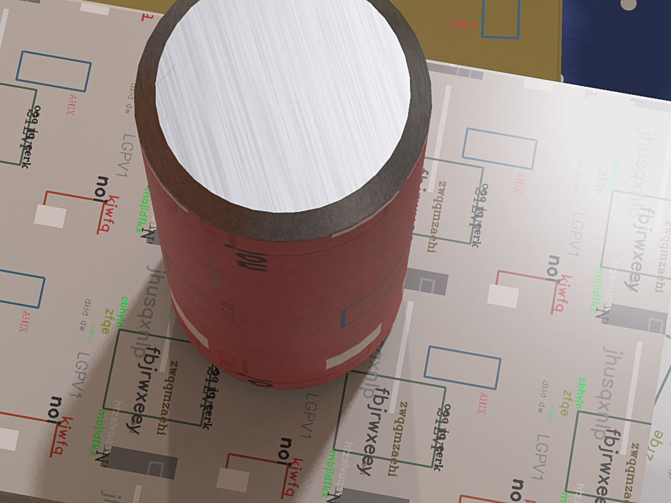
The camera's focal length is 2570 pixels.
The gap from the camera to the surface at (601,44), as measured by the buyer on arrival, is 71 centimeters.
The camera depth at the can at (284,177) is 47.8 centimeters.
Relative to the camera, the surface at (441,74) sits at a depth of 63.4 centimeters.
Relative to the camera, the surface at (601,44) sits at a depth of 71 centimeters.
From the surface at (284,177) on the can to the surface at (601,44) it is 25 centimeters.
